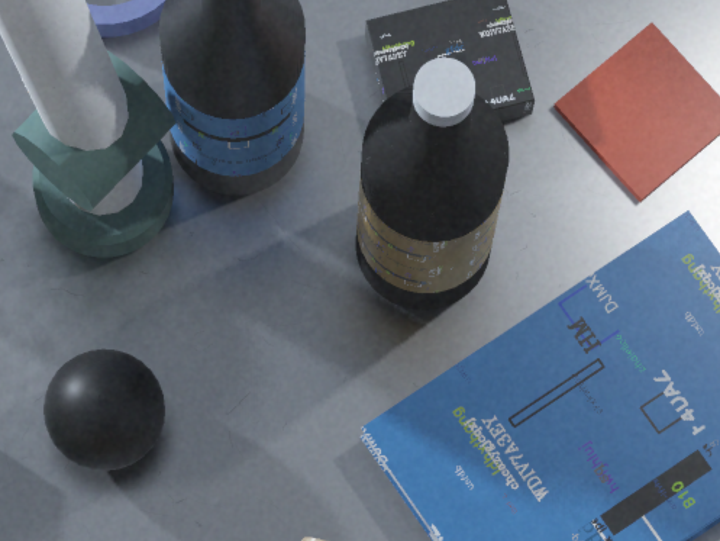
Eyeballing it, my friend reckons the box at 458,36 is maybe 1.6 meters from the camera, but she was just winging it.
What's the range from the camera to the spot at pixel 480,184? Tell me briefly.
It's roughly 1.97 meters from the lens.
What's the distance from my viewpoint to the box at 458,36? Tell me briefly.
The camera is 2.17 meters from the box at 458,36.
